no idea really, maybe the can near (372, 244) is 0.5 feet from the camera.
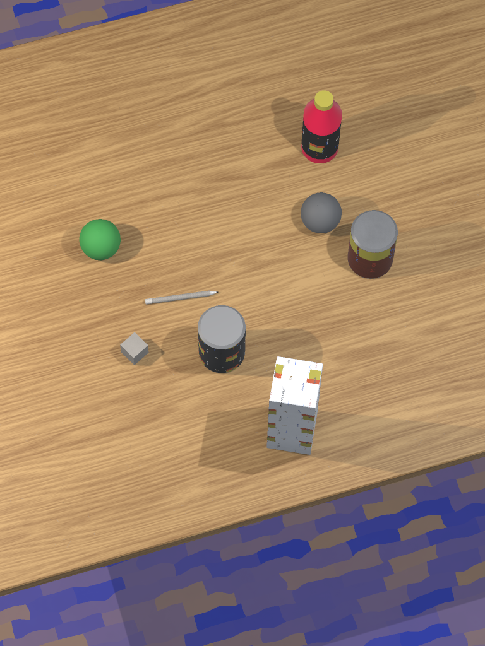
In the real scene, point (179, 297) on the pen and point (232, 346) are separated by 0.6 feet, point to point.
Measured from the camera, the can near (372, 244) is 10.8 feet away.
